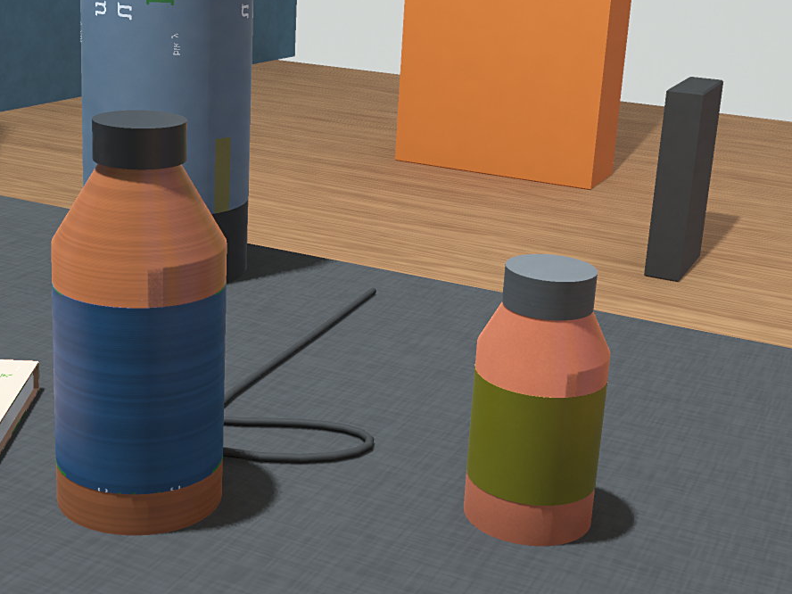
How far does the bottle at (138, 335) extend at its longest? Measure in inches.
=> about 5.4 inches
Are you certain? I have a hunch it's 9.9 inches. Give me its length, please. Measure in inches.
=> about 5.4 inches
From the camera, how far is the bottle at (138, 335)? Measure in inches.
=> about 15.4 inches
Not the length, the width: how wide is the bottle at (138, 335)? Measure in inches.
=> about 2.2 inches
